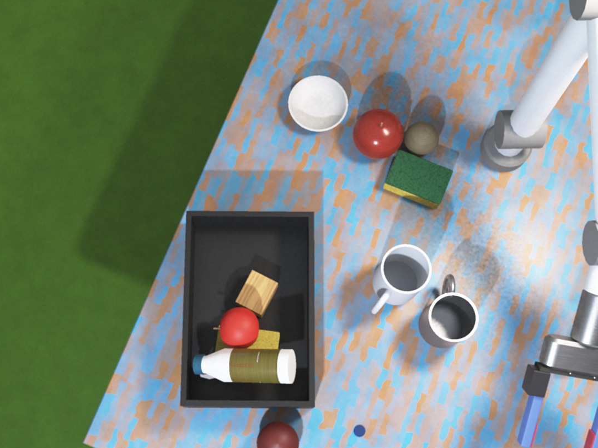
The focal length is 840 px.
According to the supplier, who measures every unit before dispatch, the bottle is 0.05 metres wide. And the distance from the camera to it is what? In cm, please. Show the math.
True size = 5.0 cm (from the question)
Edge pixels: (243, 382), (244, 349)
Size in pixels = √((244 - 243)² + (382 - 349)²) = 33 px
Depth = focal length · true size / size in pixels = 840 · 5.0 / 33 = 127.3 cm
